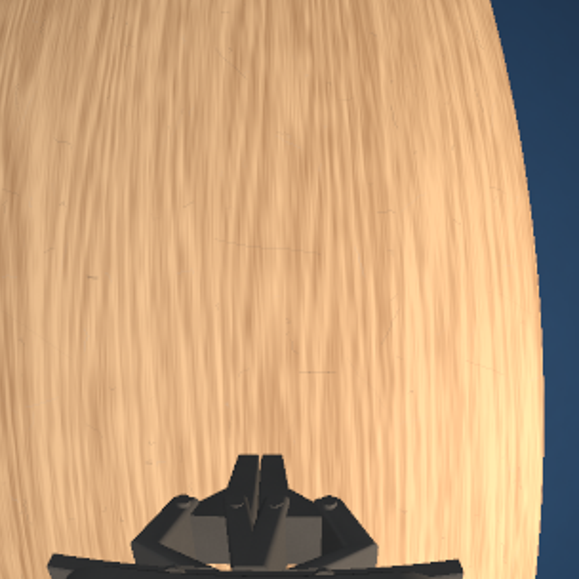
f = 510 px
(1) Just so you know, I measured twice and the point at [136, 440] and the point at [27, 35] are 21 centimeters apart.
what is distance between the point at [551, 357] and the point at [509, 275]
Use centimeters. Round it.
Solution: 94
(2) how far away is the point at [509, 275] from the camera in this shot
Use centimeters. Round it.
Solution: 24
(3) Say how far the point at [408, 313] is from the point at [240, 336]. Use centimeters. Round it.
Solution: 8
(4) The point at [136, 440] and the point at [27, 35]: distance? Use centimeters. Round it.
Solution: 21
